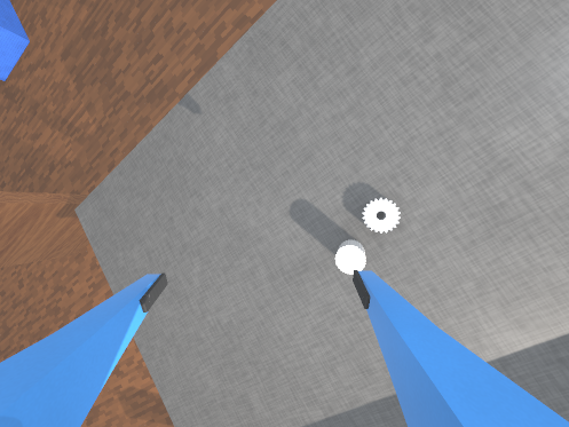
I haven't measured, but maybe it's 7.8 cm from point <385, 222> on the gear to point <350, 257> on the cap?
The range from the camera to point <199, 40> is 132.1 cm.
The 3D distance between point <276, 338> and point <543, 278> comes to 21.8 cm.
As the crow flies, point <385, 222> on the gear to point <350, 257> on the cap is 4 cm.
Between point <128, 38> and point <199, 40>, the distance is 59.6 cm.
